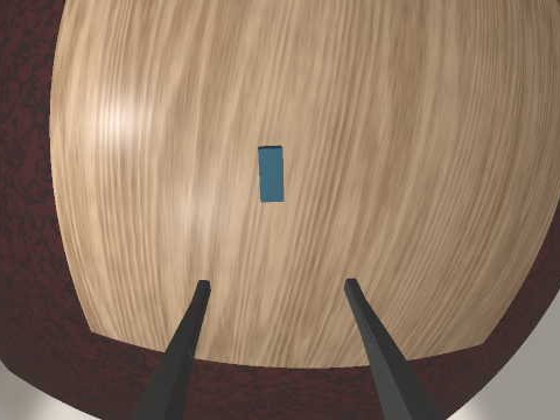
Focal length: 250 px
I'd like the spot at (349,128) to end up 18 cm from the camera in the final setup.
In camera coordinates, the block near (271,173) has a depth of 30.5 cm.
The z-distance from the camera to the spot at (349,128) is 31.6 cm.
